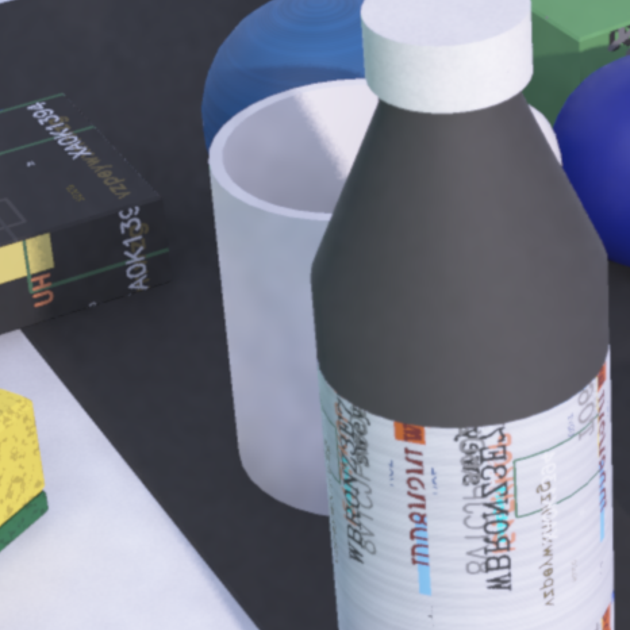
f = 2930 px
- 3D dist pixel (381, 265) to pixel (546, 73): 30 cm.
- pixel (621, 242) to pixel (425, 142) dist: 24 cm.
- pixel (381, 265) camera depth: 53 cm.
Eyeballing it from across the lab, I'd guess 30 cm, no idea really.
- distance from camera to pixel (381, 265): 53 cm.
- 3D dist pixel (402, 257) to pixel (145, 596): 18 cm.
